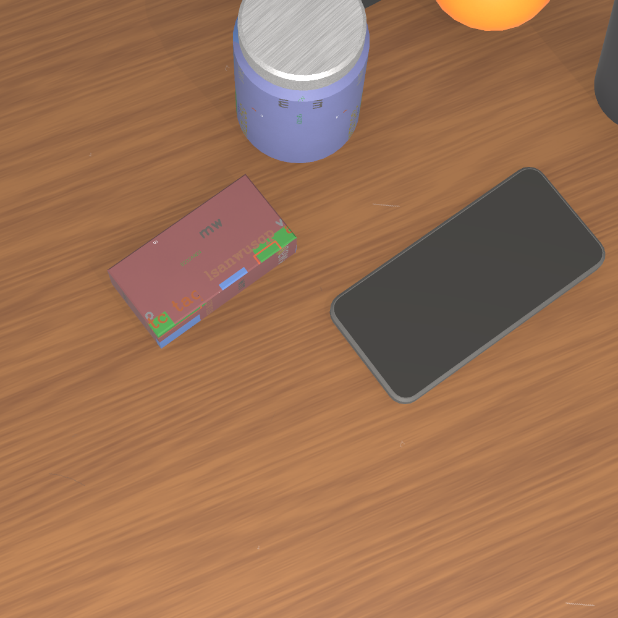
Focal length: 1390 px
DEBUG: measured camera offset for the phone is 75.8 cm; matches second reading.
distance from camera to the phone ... 75.8 cm.
